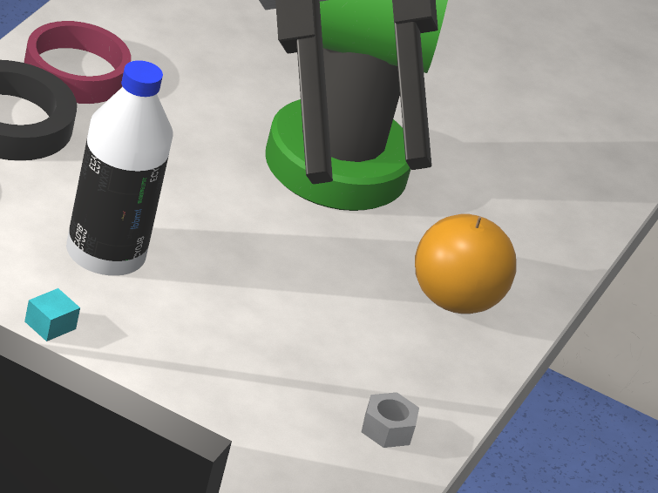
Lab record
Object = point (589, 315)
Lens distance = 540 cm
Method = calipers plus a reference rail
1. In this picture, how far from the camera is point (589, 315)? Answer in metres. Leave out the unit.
5.4
